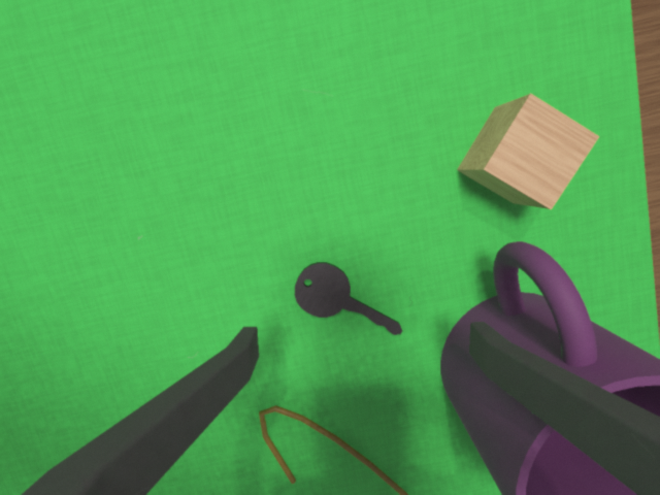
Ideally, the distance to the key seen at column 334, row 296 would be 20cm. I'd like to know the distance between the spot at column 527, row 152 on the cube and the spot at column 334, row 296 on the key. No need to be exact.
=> about 10cm
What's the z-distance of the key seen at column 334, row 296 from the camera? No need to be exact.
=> about 19cm
